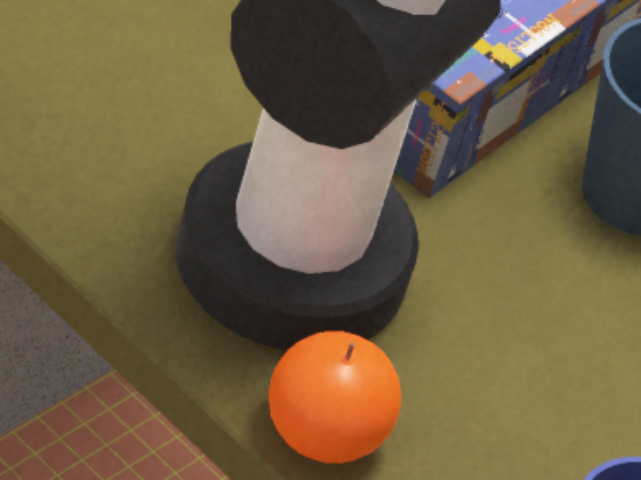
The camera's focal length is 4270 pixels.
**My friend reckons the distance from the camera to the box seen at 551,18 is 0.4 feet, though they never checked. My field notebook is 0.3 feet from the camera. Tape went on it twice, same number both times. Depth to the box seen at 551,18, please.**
That's 7.2 feet.

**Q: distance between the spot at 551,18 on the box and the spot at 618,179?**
I get 0.3 feet.

